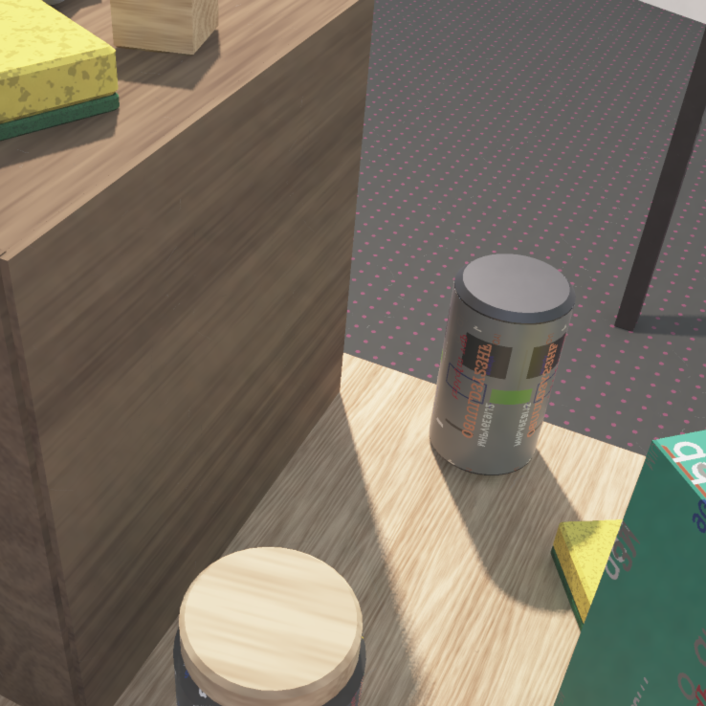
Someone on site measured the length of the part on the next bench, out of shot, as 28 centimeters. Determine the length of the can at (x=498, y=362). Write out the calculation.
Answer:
Distance ≈ 56.8 cm
Opposite edges: (469, 472), (523, 256)
Apparent size = sqrt((523 - 469)^2 + (472 - 256)^2) = 223 px
Focal length ≈ 970 px
True size = distance * apparent size / focal length = 56.8 * 223 / 970 = 13.1 cm
